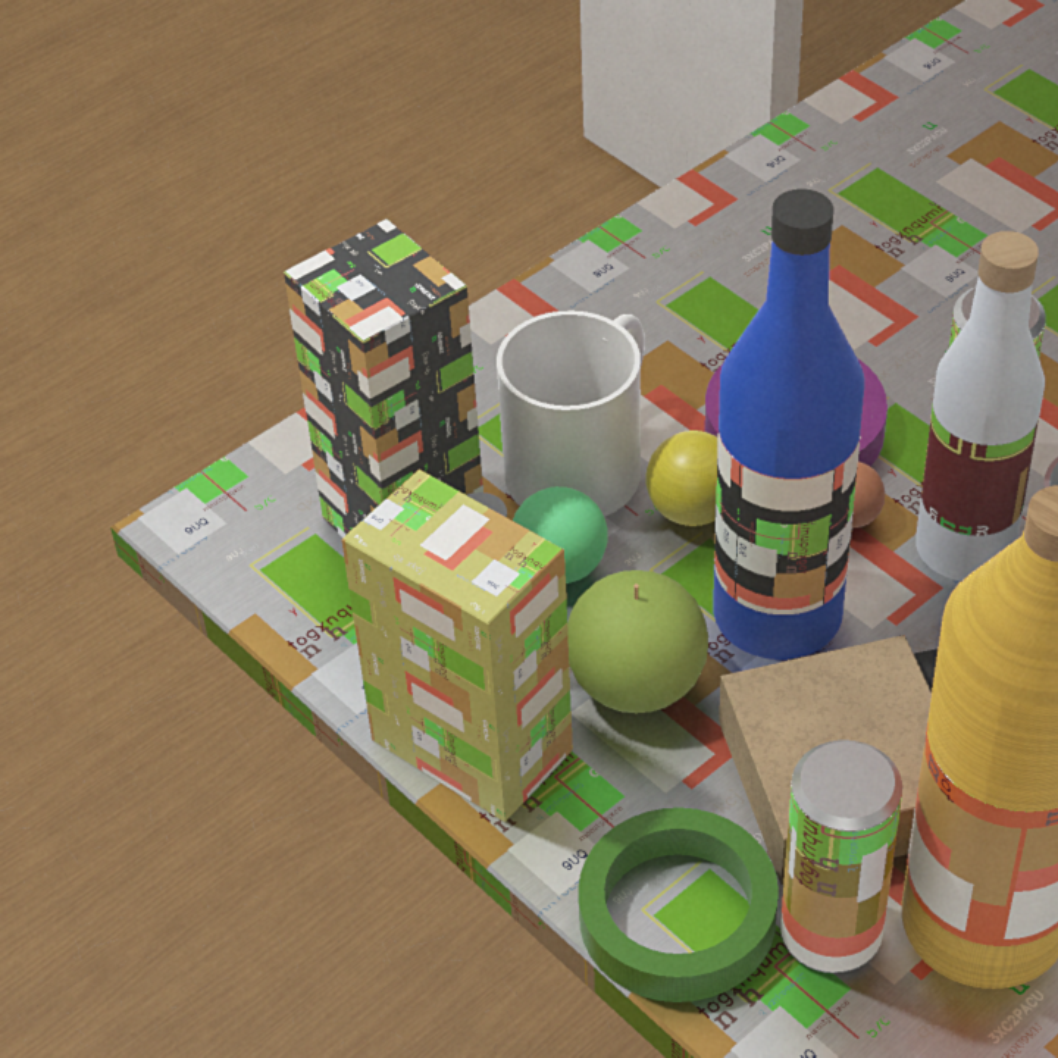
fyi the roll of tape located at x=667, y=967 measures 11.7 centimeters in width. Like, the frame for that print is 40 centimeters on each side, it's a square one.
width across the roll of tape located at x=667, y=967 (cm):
11.7
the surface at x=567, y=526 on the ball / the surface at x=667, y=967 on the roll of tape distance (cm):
32.6
